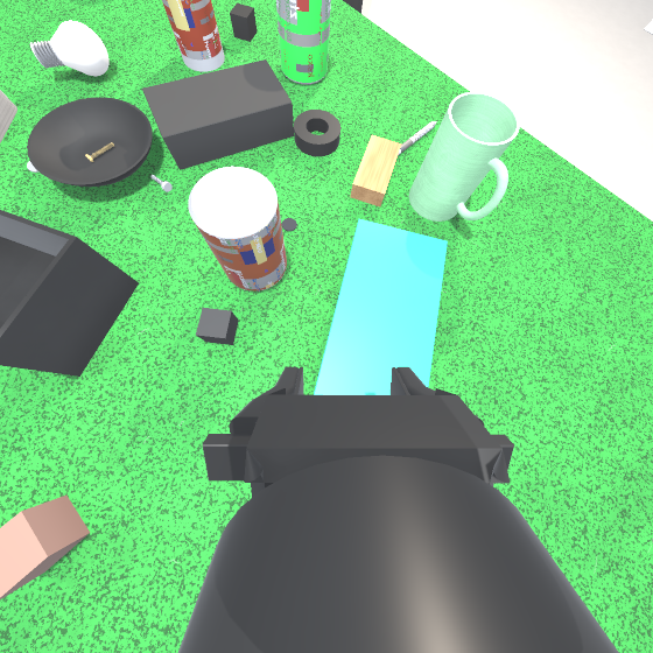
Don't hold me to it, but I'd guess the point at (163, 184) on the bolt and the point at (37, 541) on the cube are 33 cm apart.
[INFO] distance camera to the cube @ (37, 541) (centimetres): 20.4
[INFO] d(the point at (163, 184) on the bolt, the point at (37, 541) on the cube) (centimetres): 36.9
